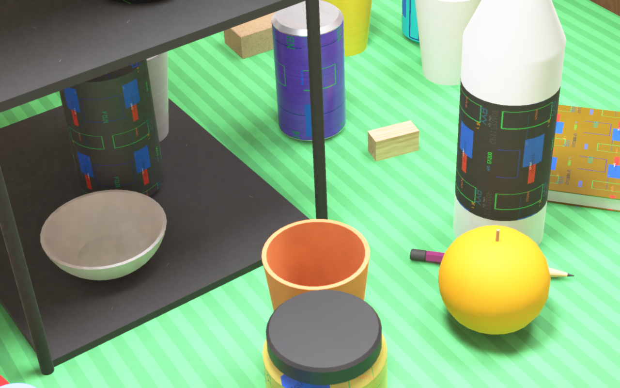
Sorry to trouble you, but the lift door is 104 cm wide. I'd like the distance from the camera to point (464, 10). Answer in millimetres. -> 1041
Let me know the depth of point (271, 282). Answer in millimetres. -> 723
